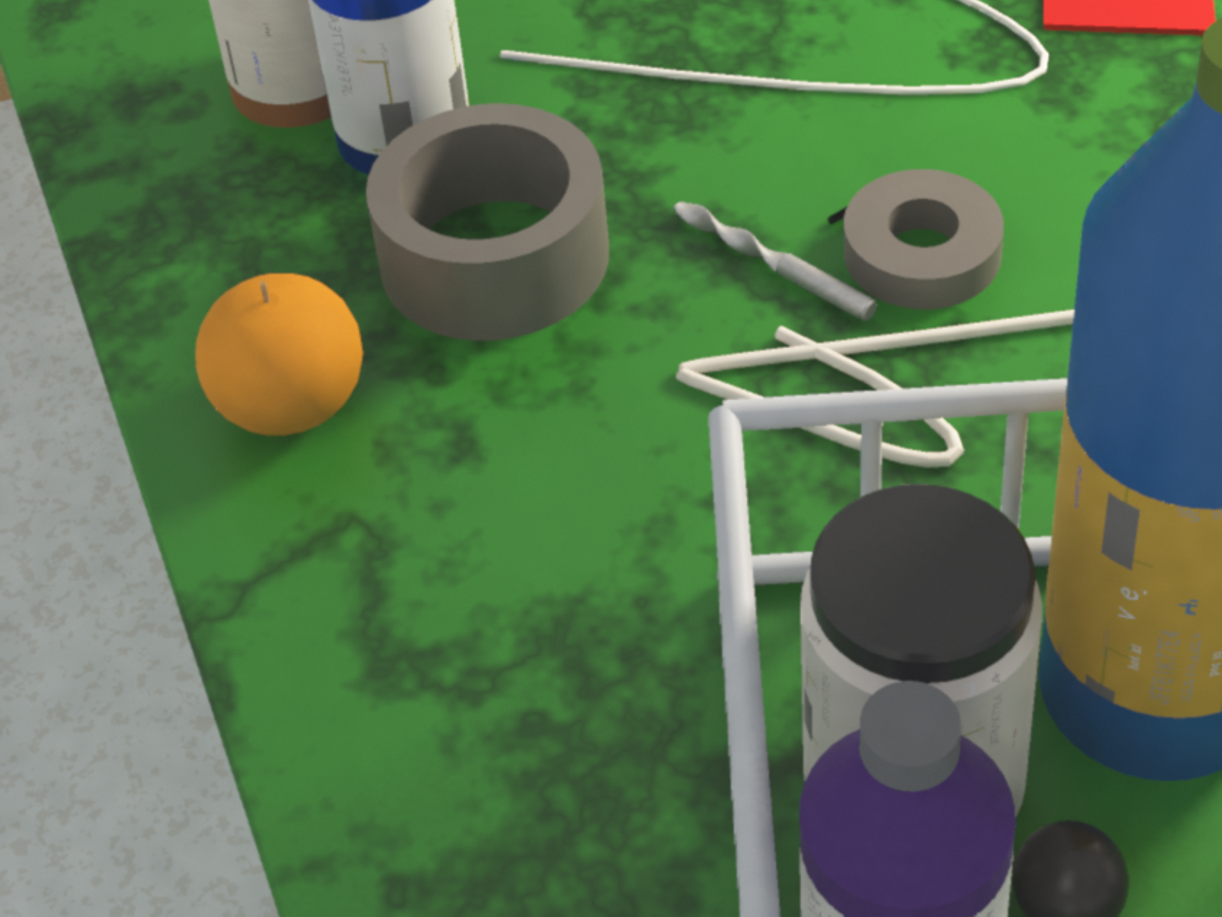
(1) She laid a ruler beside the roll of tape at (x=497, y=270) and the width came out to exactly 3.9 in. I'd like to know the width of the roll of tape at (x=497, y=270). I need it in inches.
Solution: 3.9
